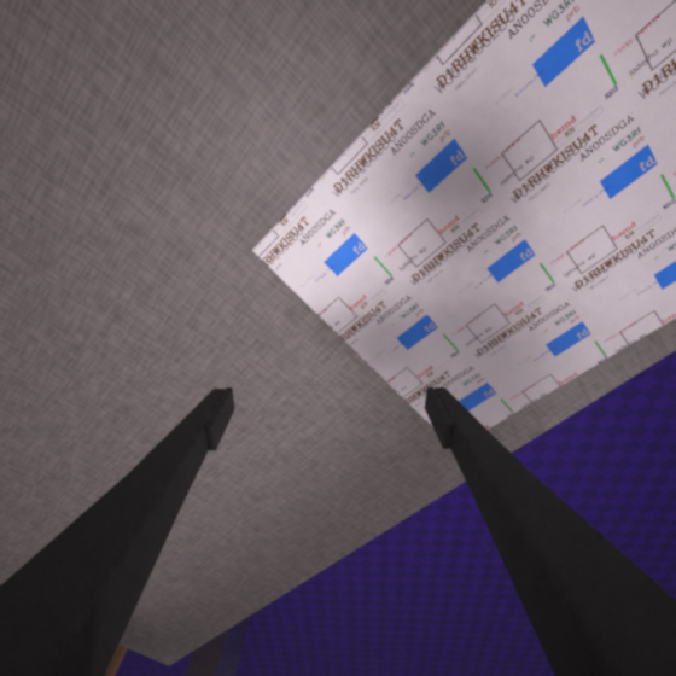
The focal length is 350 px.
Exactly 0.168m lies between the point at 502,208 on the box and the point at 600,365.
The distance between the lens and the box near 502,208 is 0.149m.
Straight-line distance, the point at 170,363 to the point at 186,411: 0.044m.
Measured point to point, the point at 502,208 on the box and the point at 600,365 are 0.168m apart.
